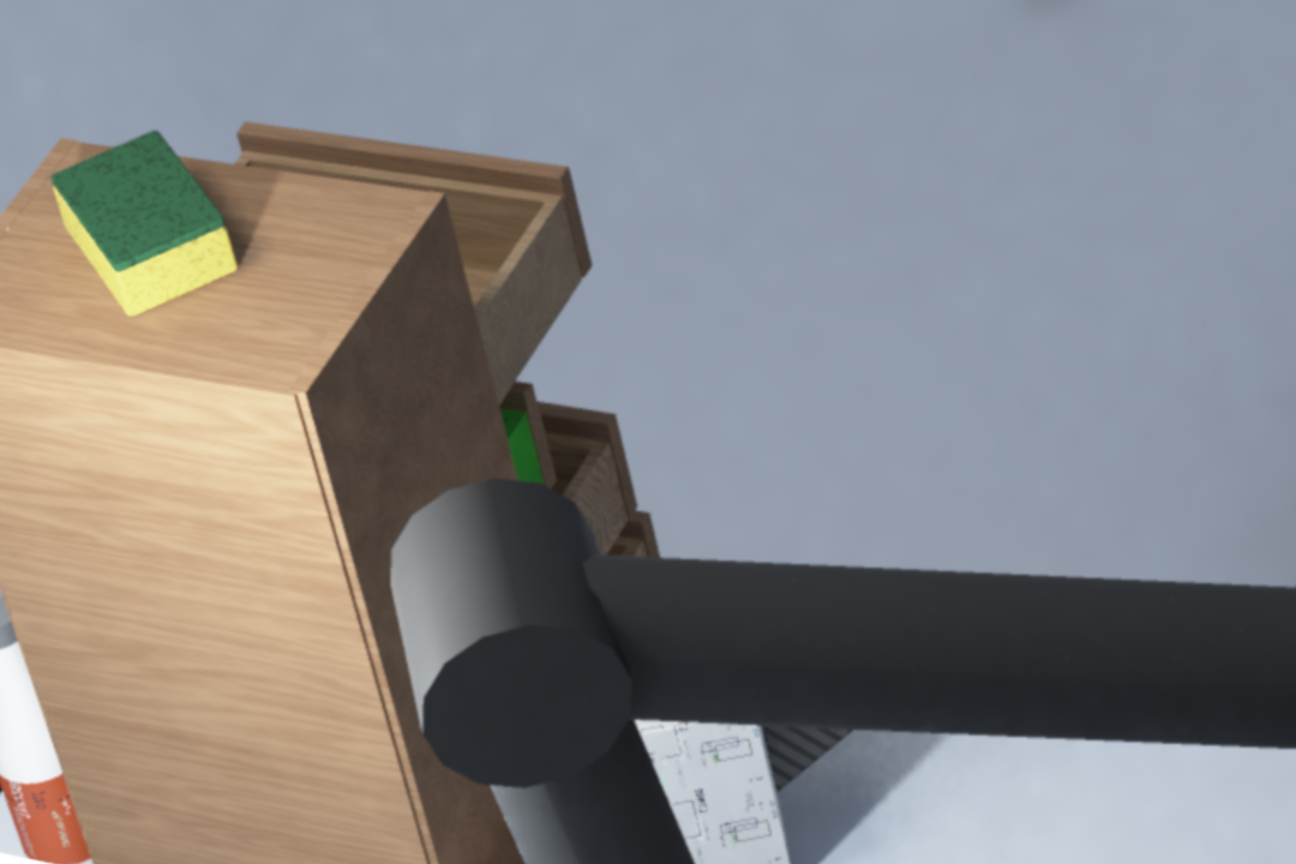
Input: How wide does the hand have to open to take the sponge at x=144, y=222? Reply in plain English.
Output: In reality, the sponge at x=144, y=222 is 8 cm wide.
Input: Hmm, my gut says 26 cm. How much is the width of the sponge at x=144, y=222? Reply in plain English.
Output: Width-wise, the sponge at x=144, y=222 comes in at 8 cm.
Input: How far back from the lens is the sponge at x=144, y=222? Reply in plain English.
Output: The camera sees the sponge at x=144, y=222 at a depth of 316 cm.
